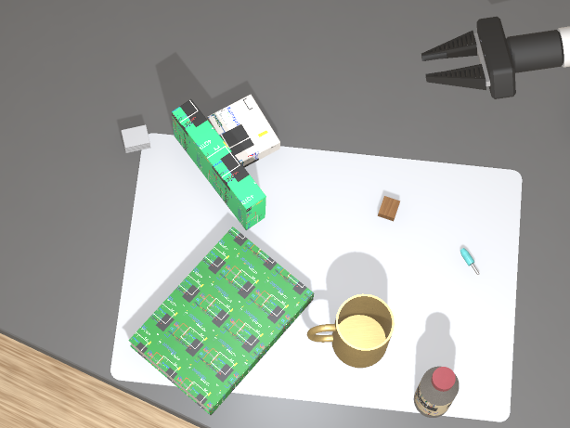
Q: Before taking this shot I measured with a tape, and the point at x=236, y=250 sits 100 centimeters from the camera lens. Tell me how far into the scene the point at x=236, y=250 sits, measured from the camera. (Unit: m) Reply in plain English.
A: The stated value is 1 m.
